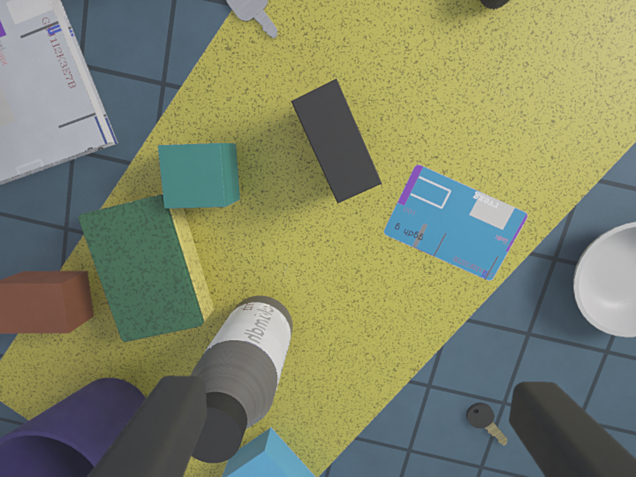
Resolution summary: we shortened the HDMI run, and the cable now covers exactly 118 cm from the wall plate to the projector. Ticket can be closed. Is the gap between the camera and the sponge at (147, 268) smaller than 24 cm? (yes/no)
no

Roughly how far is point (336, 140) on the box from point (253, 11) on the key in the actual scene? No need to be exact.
approx. 11 cm

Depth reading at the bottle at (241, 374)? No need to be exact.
approx. 22 cm

